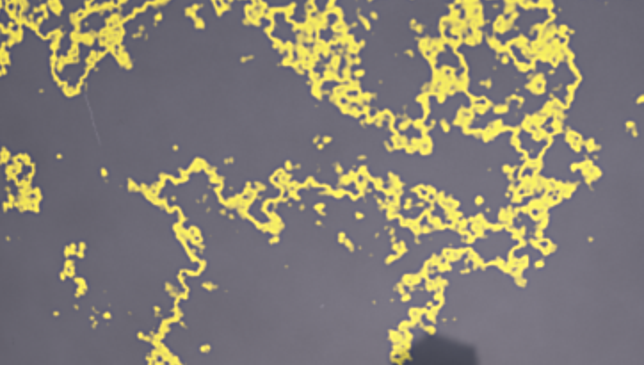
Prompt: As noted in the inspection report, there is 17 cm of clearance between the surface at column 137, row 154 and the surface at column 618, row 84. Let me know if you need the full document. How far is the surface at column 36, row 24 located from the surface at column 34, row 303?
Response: 11.1 cm

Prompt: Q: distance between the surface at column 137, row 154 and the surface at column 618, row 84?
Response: 17 cm

